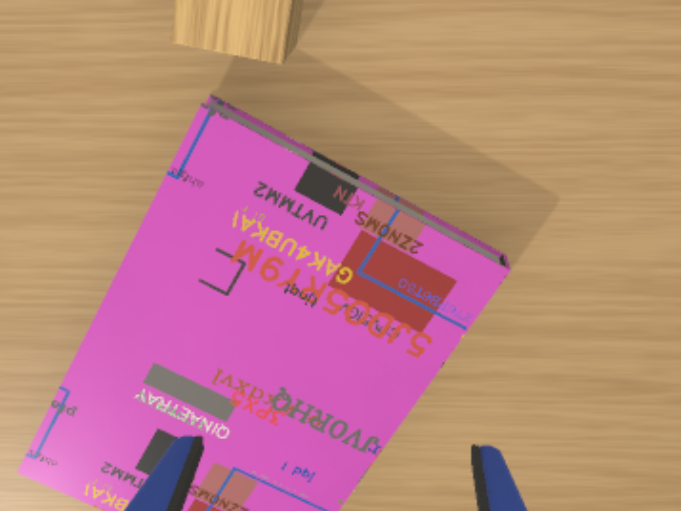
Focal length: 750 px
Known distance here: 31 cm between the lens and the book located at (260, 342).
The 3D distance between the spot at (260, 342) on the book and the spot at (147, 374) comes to 5 cm.
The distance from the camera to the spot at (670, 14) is 25.5 cm.
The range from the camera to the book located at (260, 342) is 31 cm.
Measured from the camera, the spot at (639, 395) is 32.5 cm away.
